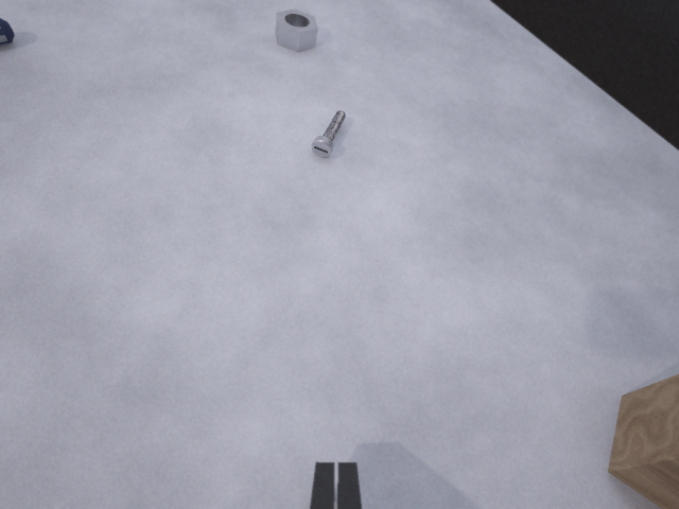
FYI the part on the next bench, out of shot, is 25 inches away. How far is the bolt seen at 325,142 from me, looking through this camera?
8.5 inches
